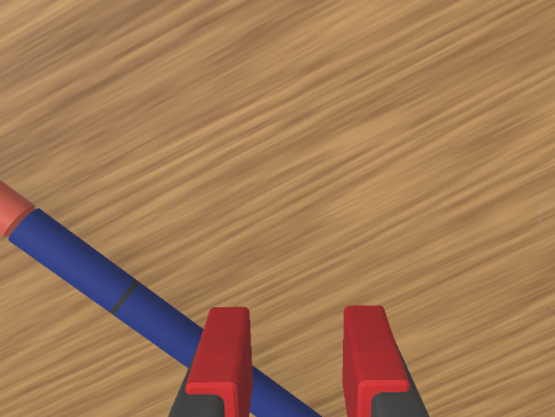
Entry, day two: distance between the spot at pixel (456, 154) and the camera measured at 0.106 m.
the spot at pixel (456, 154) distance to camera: 0.106 m
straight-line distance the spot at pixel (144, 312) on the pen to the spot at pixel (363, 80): 0.069 m
